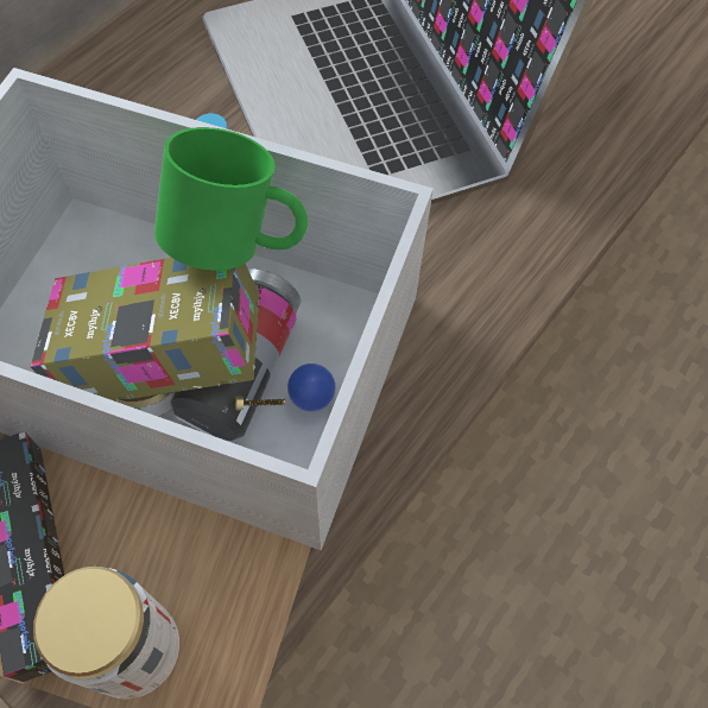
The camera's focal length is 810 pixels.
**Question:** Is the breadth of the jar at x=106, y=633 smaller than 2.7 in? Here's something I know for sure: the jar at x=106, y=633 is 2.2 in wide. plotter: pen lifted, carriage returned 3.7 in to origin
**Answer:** yes

